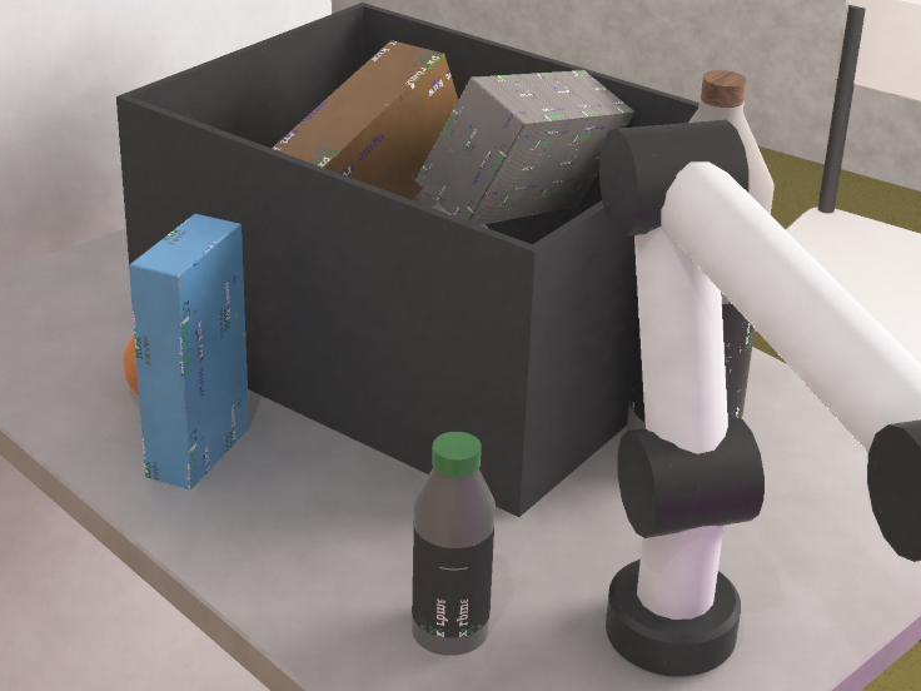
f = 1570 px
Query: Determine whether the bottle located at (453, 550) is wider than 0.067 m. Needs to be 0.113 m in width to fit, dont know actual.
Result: No
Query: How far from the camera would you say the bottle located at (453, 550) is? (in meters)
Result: Approximately 0.978 m
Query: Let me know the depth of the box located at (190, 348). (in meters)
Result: Approximately 1.111 m
